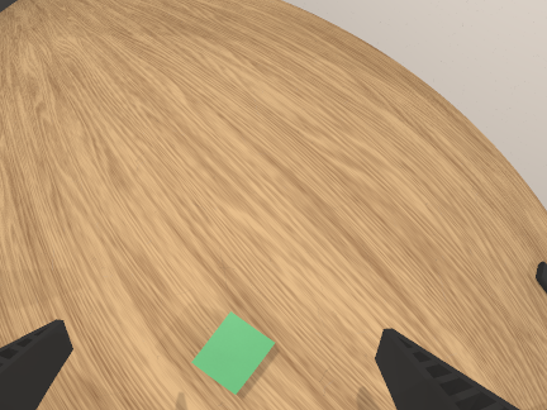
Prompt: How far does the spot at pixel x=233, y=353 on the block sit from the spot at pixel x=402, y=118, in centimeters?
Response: 25.7 cm

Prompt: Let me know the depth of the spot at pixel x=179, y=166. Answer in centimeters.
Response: 21.2 cm

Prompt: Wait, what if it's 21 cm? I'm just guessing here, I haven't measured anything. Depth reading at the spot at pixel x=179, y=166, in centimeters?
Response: 21.2 cm

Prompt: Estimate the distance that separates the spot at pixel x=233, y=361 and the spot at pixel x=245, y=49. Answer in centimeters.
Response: 30.7 cm

